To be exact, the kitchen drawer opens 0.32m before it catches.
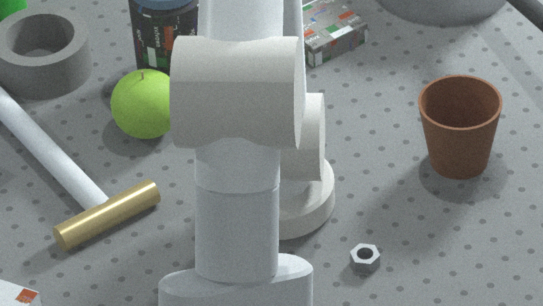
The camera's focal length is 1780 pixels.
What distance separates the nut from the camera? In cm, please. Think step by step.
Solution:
Physical span ≈ 2.8 cm
Edge pixels: (350, 258), (379, 258)
Apparent span = 379 − 350 = 29 px
Depth = focal length × physical span ÷ apparent span = 1780 × 2.8 ÷ 29 = 171.9 cm
